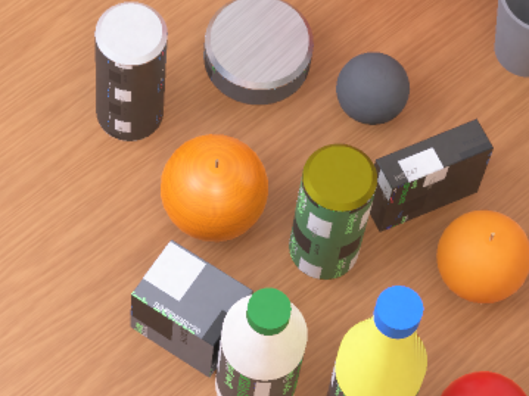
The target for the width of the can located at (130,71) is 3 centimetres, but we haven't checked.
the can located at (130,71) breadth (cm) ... 5
